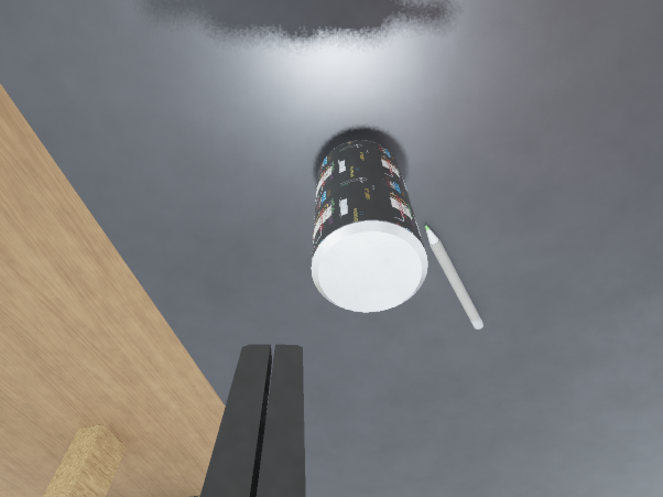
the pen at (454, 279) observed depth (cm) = 38
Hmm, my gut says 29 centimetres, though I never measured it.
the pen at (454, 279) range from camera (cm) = 38
